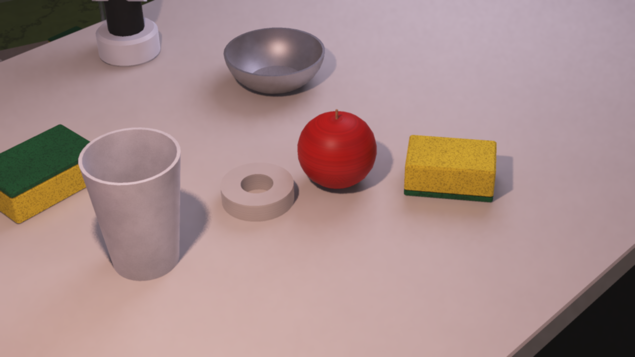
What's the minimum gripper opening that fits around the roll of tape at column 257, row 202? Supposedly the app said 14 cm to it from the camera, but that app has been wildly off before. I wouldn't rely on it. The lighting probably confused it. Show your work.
Distance from the camera ≈ 93.6 cm
Opposite edges: (221, 192), (293, 192)
Size in pixels = 293 - 221 = 72 px
Focal length ≈ 980 px
Actual size = distance from the camera × size in pixels / focal length = 93.6 × 72 / 980 = 6.9 cm
